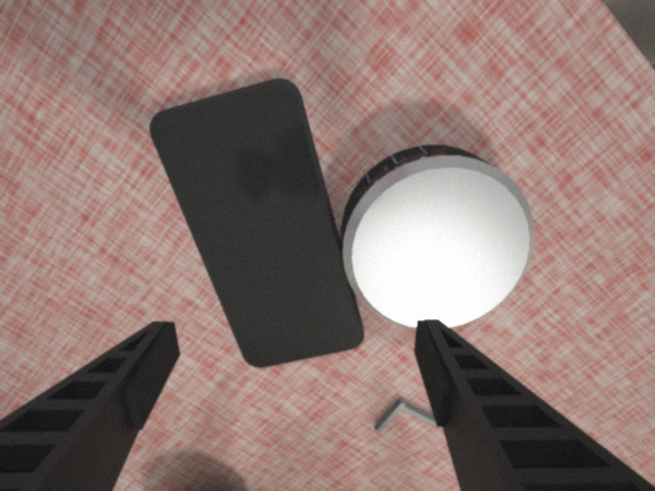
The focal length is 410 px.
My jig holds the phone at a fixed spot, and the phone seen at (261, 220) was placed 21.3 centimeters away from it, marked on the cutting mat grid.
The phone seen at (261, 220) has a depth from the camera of 21.3 centimeters.
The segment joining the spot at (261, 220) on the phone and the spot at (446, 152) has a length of 9.6 centimeters.
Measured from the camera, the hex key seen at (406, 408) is 26.6 centimeters away.
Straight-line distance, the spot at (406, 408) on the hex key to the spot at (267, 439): 9.8 centimeters.
